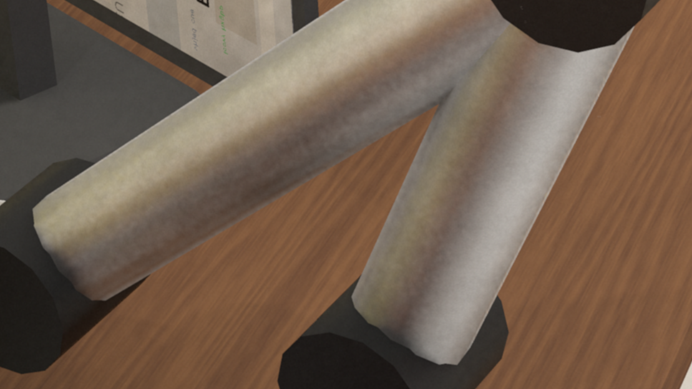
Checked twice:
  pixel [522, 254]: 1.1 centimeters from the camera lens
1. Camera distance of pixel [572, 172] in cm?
Around 132.4 centimeters
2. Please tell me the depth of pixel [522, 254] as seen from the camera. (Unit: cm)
It looks closer to 126 centimeters, so I'd double-check that 1.1 centimeters.
